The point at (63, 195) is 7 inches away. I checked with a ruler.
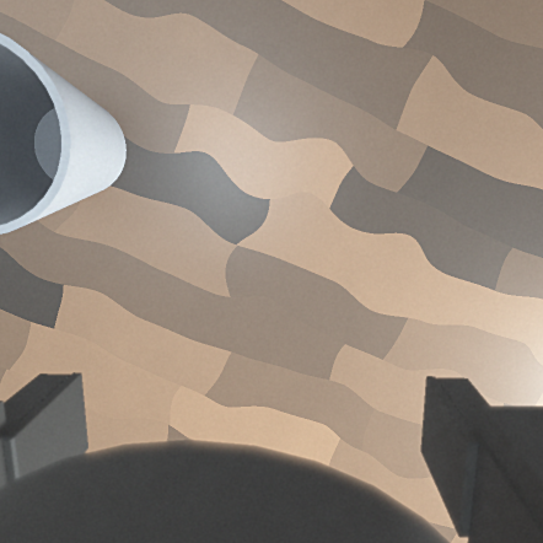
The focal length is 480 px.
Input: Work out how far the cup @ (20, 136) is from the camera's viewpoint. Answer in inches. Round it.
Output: 9 inches
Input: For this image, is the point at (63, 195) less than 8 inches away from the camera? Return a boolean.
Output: true
